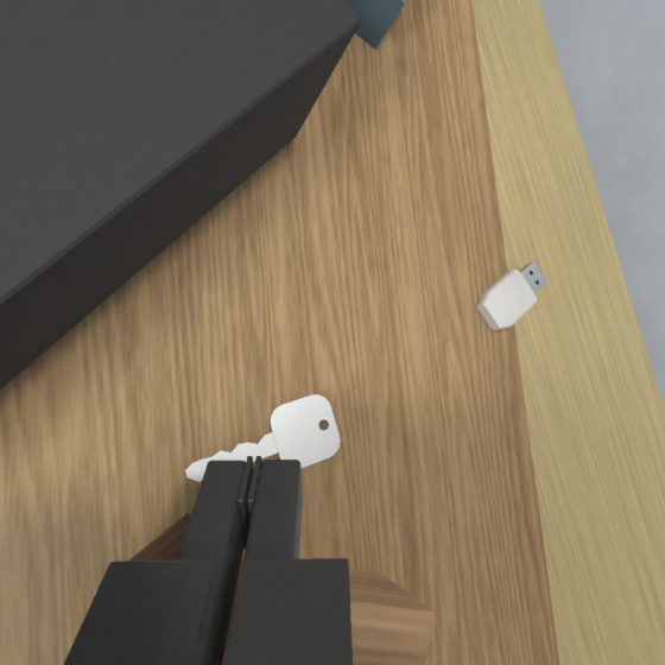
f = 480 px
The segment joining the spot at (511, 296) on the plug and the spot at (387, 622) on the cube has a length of 13.9 cm.
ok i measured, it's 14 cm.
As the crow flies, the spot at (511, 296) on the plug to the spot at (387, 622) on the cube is 14 cm.
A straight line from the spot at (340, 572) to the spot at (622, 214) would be 53.3 cm long.
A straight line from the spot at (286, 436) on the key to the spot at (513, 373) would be 11 cm long.
